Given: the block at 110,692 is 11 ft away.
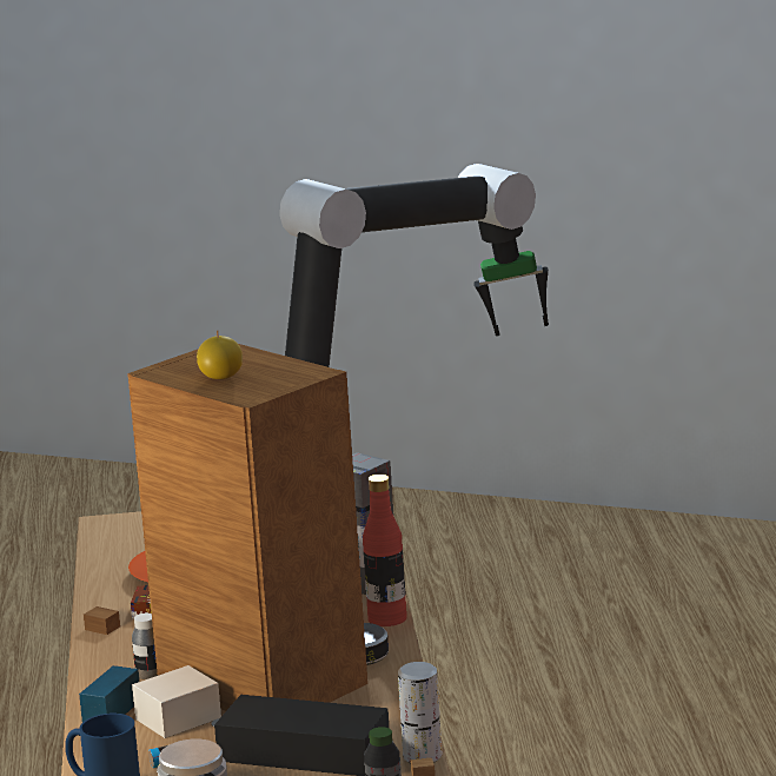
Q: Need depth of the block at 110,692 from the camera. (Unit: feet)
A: 11 ft
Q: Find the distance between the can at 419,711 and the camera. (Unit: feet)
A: 10.5 ft
